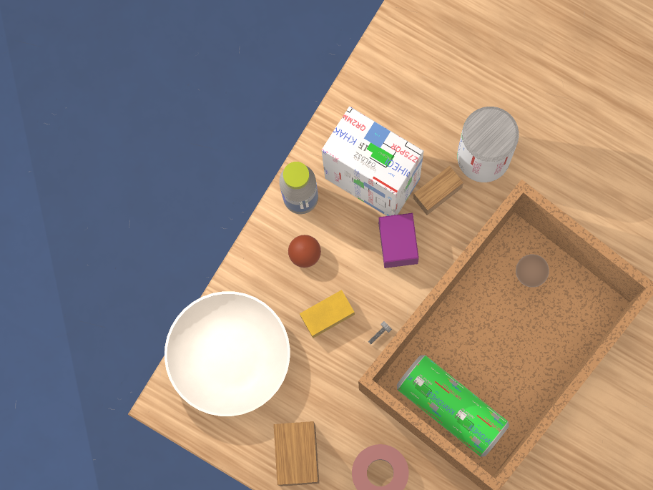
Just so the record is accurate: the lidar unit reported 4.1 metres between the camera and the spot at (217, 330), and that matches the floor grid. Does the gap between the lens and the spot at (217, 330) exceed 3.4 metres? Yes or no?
Yes

